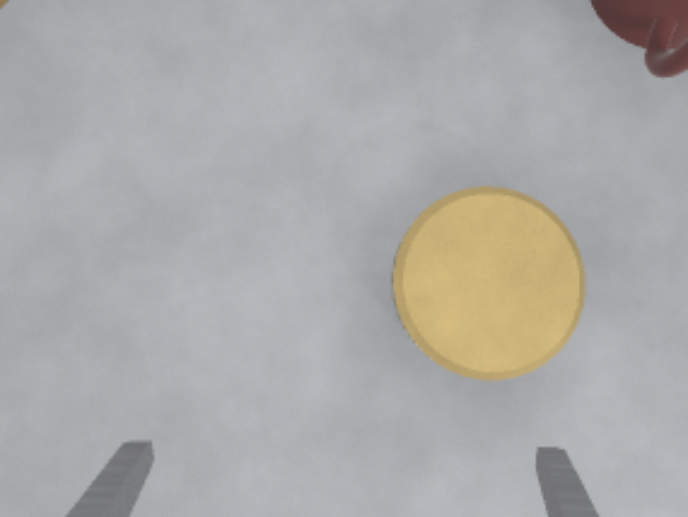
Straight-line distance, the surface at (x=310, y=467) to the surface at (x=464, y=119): 0.185 metres.
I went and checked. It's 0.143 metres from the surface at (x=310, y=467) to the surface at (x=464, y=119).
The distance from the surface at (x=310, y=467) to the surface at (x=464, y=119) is 0.143 metres.
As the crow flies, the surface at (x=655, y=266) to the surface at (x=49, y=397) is 0.232 metres.
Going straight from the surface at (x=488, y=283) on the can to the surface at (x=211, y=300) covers 0.103 metres.
